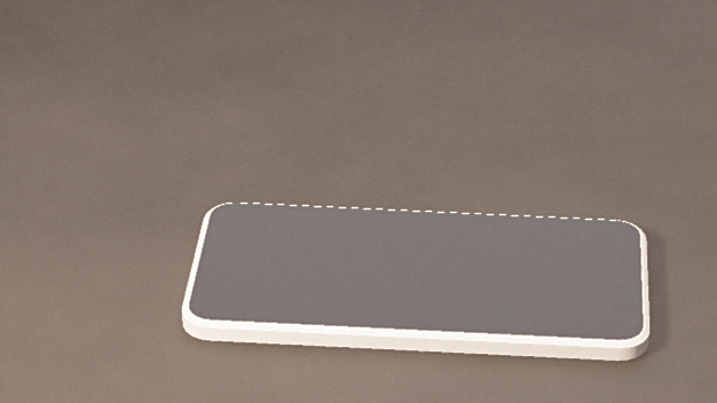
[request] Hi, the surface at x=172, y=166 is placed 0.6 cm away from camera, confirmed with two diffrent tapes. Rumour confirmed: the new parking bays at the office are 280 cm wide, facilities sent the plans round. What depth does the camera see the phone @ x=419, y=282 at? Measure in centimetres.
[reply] 79.4 cm
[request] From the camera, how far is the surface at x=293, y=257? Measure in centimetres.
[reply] 80.6 cm
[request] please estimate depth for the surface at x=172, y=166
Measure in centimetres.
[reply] I think there's been a mix-up: it looks like 86.9 cm, not 0.6 cm.
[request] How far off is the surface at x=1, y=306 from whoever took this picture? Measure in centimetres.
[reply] 79.6 cm
